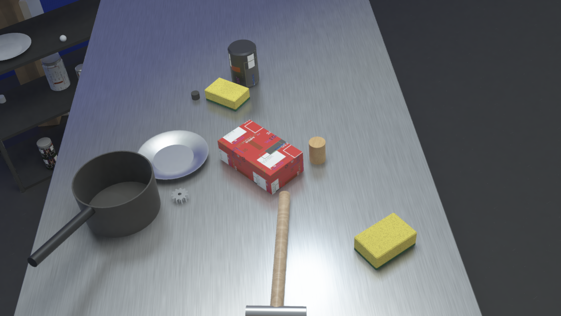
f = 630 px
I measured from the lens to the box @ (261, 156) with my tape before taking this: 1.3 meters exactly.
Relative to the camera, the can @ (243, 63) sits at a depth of 1.5 meters.
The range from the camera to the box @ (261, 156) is 1.3 meters.
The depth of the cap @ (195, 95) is 1.5 meters.
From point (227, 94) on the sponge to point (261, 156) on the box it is 0.3 meters.
